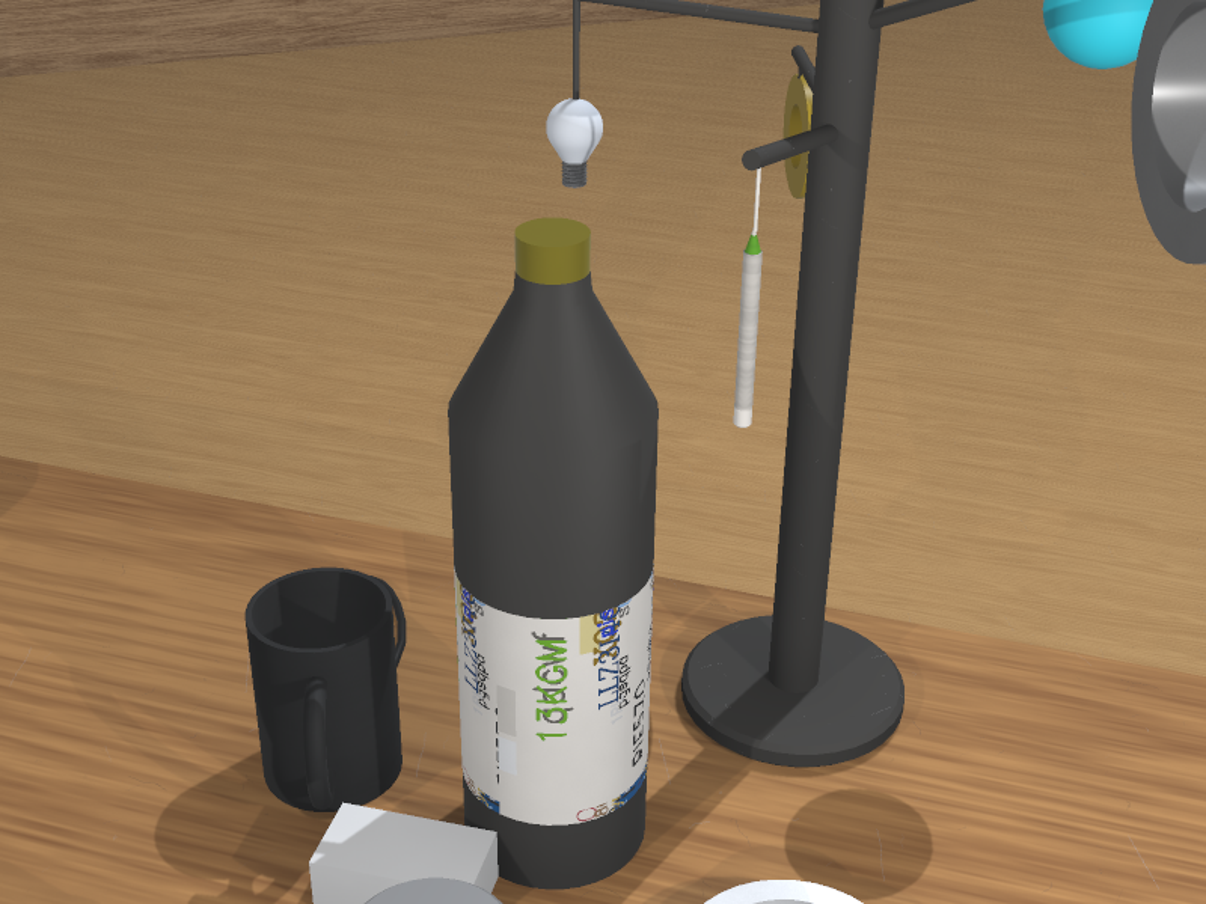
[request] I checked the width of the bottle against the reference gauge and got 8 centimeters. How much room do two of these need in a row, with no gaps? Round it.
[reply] 16 centimeters
